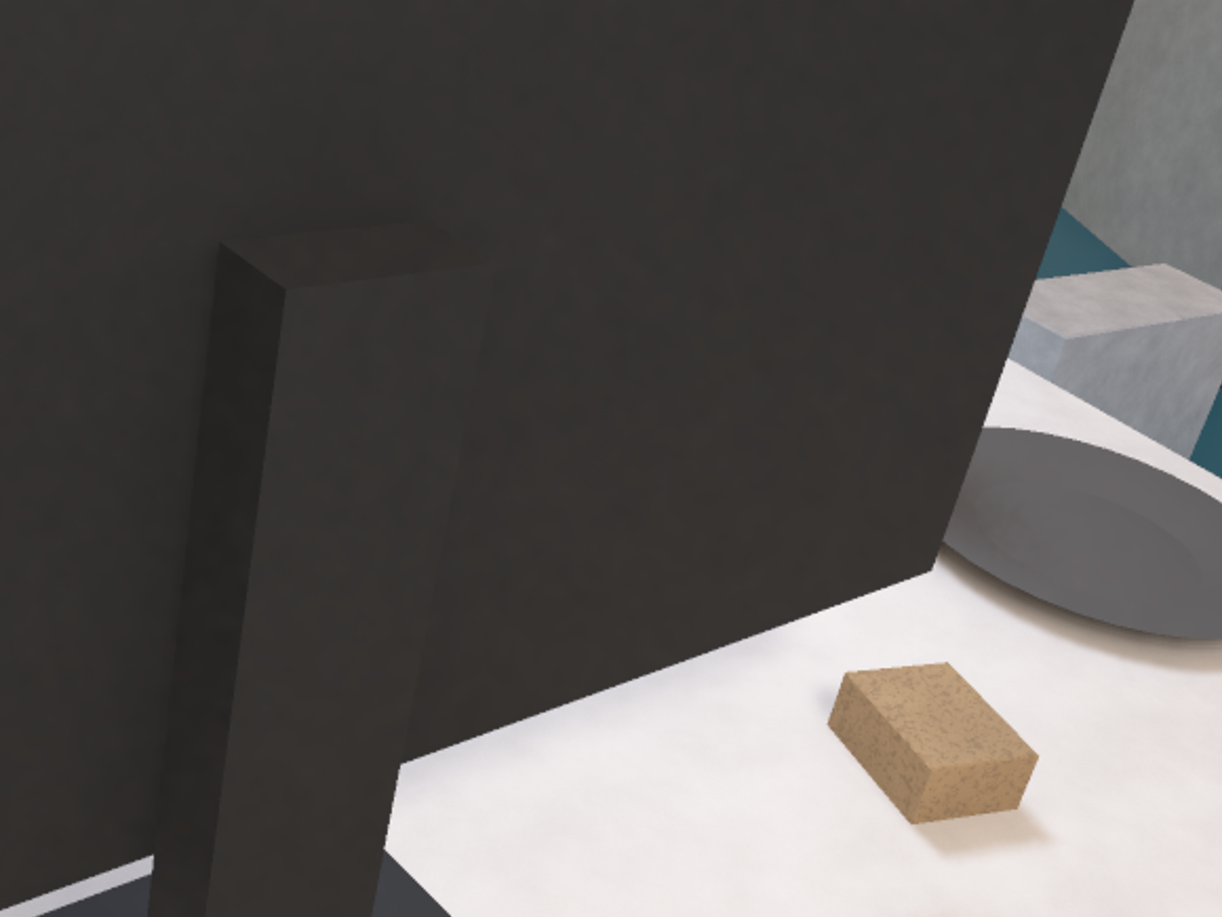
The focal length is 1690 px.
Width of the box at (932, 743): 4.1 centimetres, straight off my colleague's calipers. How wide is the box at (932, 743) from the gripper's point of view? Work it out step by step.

Actual span ≈ 4.1 cm, as given
Answer: 4.1 cm
